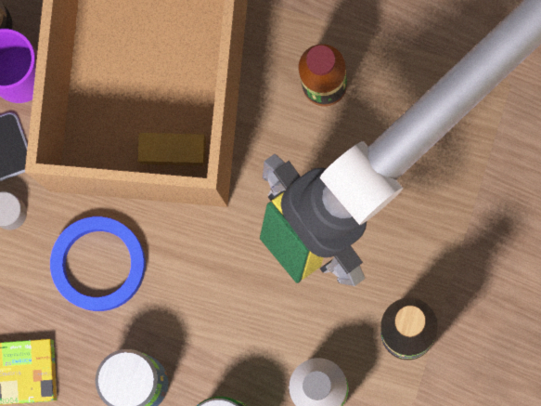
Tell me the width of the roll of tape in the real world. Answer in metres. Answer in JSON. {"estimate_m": 0.1}
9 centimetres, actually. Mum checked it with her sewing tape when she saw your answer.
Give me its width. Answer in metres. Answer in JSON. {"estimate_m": 0.09}
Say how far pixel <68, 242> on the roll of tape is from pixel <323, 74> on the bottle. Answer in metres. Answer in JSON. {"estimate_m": 0.3}
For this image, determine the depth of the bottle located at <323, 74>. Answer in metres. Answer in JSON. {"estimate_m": 1.99}
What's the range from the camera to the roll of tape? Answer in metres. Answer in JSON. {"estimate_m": 2.08}
